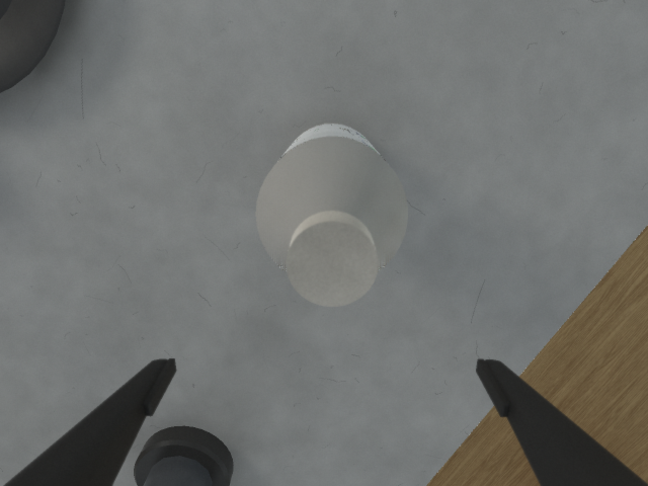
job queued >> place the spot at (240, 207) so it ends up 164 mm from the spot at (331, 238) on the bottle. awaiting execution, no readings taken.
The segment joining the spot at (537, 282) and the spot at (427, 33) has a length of 209 mm.
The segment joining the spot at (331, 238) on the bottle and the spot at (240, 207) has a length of 205 mm.
